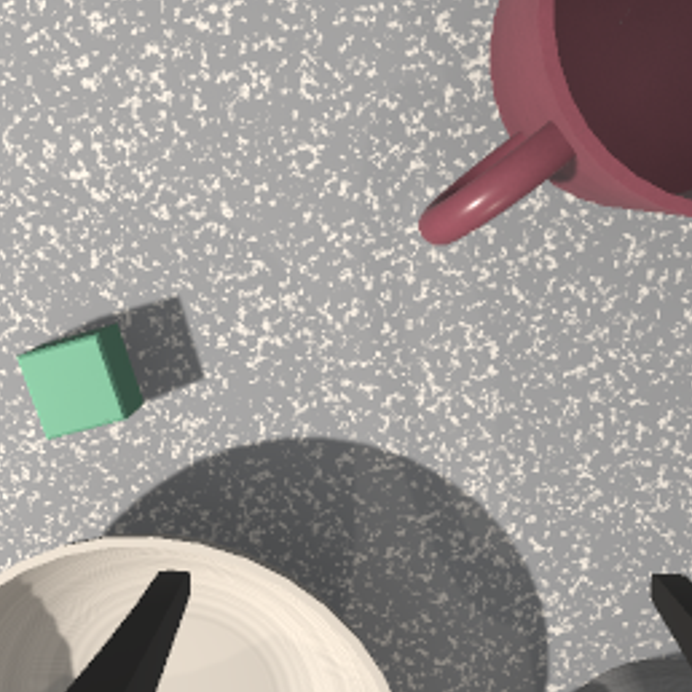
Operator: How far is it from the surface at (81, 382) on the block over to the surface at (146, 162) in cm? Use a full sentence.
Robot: The distance from the surface at (81, 382) on the block to the surface at (146, 162) is 6.9 cm.
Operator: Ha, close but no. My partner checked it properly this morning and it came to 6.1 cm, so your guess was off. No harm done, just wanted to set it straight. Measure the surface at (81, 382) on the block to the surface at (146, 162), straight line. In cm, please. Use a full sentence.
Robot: The segment joining the surface at (81, 382) on the block and the surface at (146, 162) has a length of 6.1 cm.
